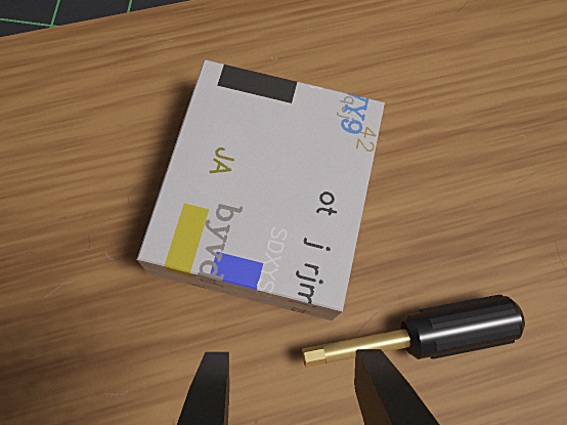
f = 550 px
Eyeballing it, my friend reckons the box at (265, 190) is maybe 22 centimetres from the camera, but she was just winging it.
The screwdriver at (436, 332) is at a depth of 26 centimetres.
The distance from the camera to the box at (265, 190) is 27 centimetres.
